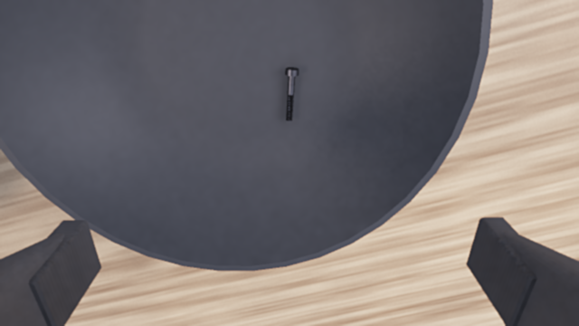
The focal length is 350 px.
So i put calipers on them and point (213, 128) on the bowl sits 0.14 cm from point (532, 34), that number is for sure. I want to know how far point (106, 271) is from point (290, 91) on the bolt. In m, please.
about 0.149 m
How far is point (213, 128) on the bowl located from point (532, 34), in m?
0.14 cm can't be right. It looks like about 0.141 m.
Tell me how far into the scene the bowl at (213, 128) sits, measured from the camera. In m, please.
about 0.159 m
